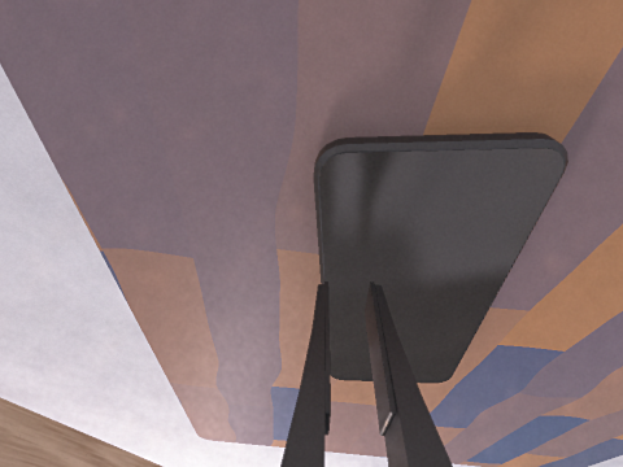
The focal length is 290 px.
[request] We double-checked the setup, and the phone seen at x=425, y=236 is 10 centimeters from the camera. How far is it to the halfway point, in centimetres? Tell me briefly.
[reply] That would be 5 cm.
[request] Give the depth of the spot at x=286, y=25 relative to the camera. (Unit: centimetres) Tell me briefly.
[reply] That's 7.1 cm.
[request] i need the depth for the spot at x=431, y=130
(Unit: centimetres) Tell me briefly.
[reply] 8.4 cm.
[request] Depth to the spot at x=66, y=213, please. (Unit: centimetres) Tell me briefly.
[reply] Depth: 11.7 cm.
